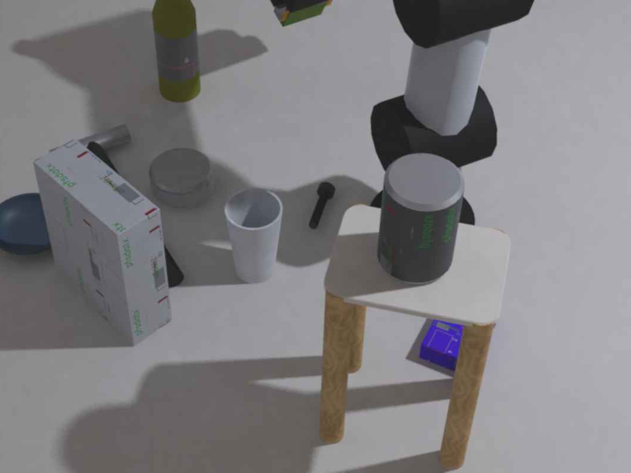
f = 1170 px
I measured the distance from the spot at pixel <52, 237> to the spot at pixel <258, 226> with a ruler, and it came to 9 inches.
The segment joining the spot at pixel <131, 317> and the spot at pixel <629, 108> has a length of 29 inches.
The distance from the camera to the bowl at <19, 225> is 54 inches.
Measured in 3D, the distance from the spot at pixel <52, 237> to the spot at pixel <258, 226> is 9 inches.
